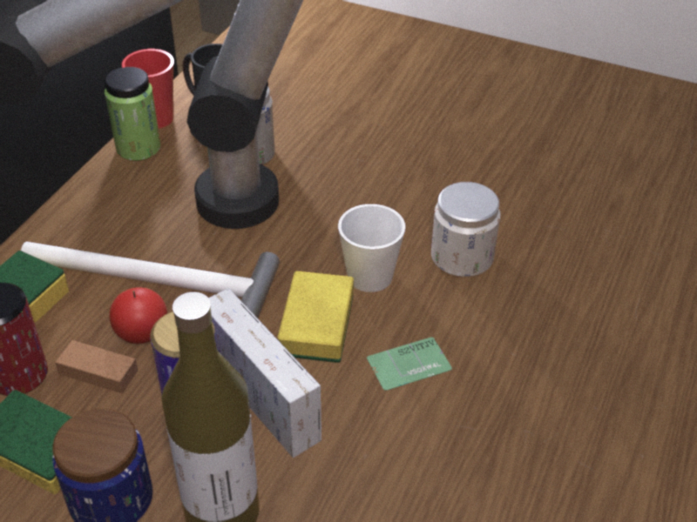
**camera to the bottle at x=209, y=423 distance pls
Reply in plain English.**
The bottle at x=209, y=423 sits 84.8 centimeters from the camera.

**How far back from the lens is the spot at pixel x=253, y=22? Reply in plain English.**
The camera is separated from the spot at pixel x=253, y=22 by 111.8 centimeters.

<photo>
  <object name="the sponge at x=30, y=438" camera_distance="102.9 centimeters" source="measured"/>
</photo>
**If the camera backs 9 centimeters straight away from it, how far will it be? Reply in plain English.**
It works out to 111.9 centimeters.

